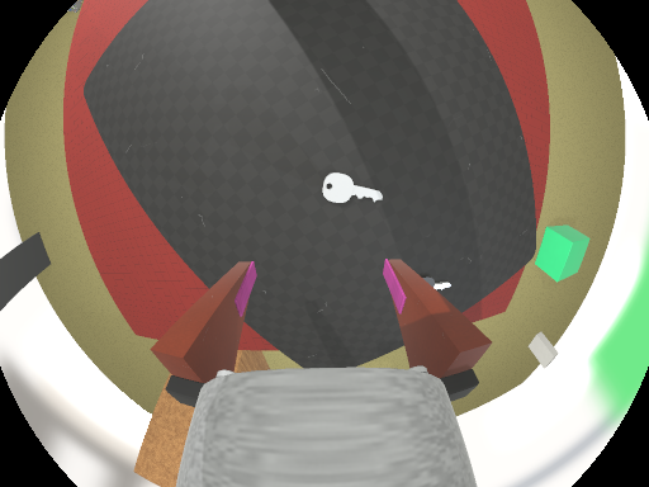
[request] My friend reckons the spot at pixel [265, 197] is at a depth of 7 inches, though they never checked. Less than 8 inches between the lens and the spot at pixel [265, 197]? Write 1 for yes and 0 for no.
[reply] 1
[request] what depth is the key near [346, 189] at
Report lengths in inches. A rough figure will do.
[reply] Around 5 inches
